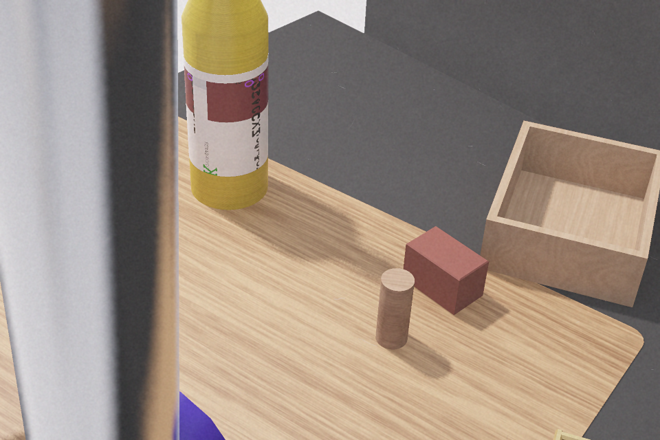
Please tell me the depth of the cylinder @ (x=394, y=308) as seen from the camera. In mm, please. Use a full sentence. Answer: Relative to the camera, the cylinder @ (x=394, y=308) sits at a depth of 829 mm.
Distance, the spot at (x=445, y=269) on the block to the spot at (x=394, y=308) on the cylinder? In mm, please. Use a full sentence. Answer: The vector from the spot at (x=445, y=269) on the block to the spot at (x=394, y=308) on the cylinder has a length of 71 mm.
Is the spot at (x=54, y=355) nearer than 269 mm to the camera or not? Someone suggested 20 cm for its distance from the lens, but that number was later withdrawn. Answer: no
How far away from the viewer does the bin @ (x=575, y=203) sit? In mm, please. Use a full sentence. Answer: The depth of the bin @ (x=575, y=203) is 1017 mm.
